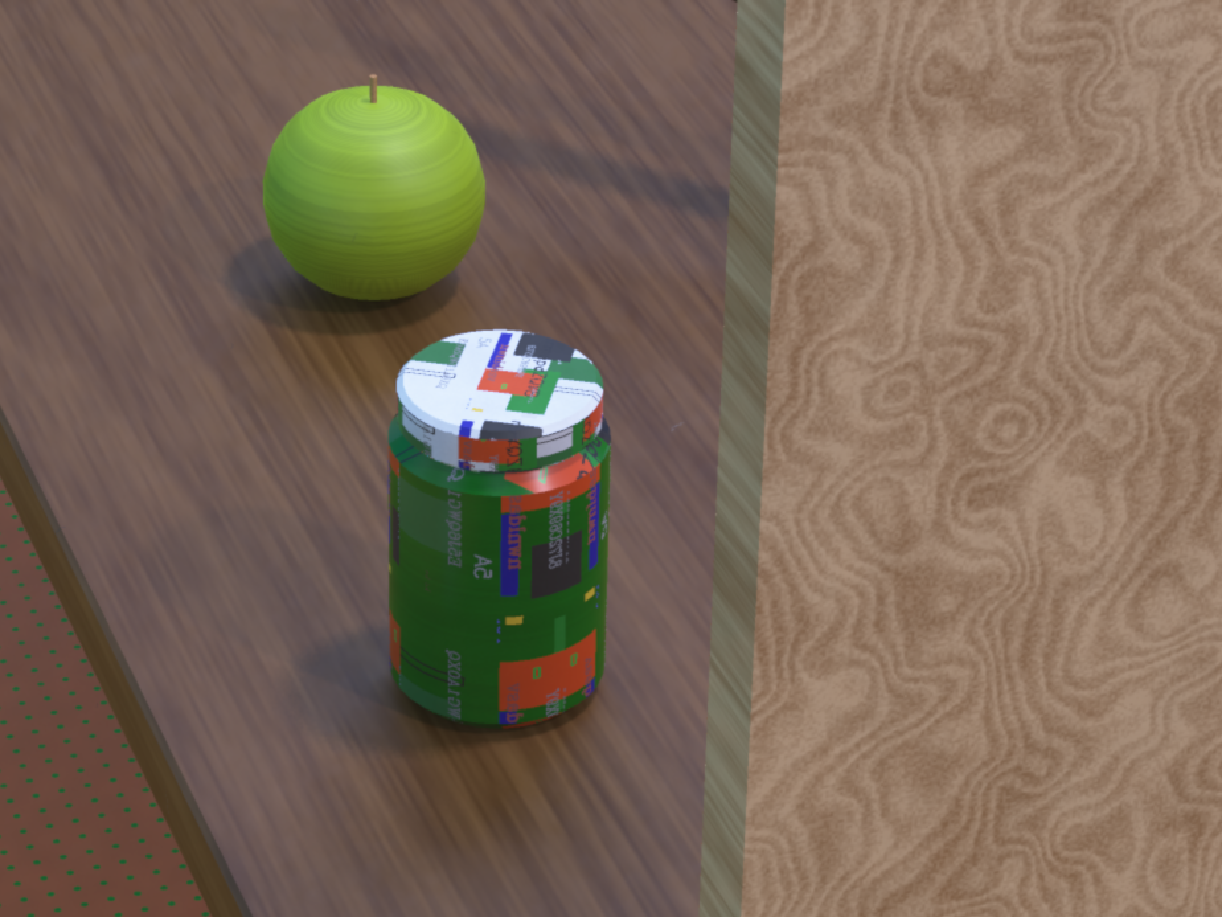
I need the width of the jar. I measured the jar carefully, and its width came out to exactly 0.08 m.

0.08 m

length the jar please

0.15 m

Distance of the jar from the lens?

1.56 m

